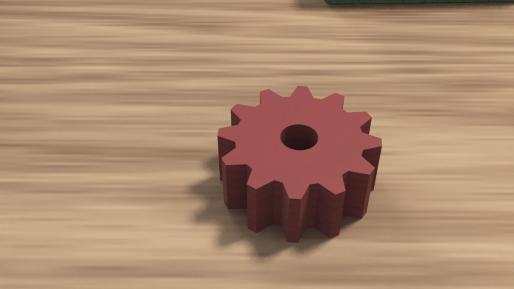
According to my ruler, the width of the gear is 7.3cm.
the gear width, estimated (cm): 7.3
